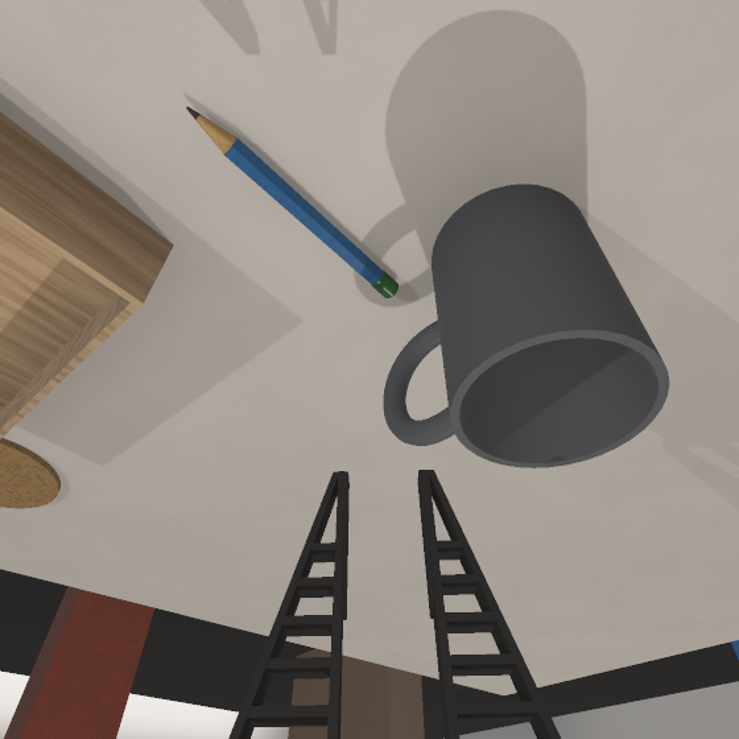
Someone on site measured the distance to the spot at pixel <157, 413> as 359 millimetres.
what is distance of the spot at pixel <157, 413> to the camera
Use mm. 359 millimetres
